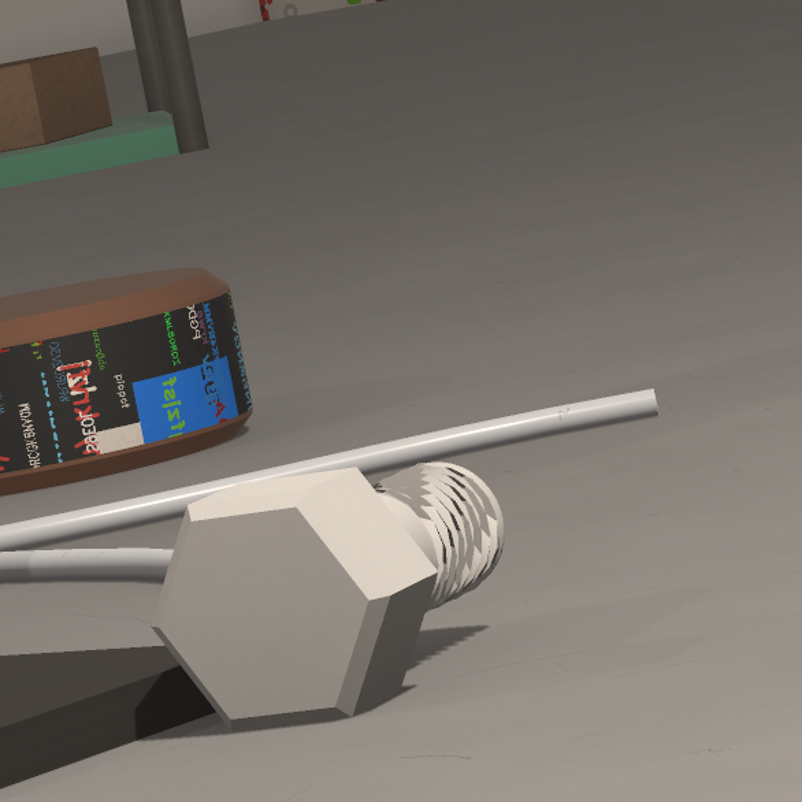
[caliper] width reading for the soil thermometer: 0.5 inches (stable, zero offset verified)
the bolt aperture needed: 1.3 inches
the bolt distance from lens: 27.3 inches
